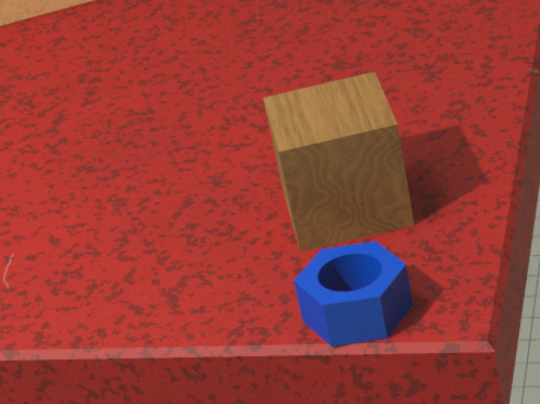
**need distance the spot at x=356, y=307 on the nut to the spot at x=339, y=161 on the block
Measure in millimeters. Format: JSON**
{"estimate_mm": 51}

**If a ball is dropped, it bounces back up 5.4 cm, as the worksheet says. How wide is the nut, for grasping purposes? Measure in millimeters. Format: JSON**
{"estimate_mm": 29}

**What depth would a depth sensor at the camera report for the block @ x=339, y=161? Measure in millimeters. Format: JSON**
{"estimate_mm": 438}

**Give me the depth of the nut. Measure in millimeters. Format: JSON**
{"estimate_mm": 405}

